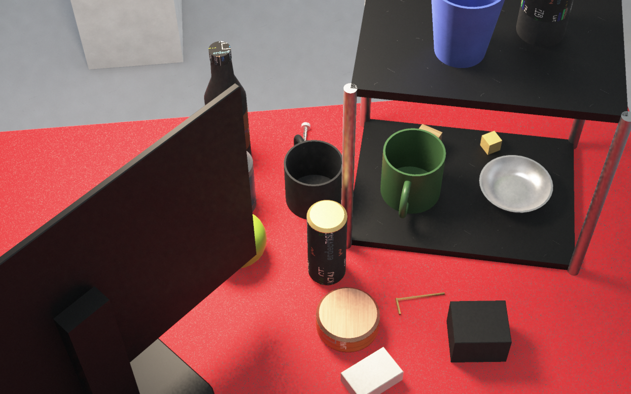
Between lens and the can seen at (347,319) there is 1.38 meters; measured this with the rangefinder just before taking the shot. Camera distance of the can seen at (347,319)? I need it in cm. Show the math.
Distance = 138.0 cm, as given
There's nothing to calculate: the depth is 138.0 cm.
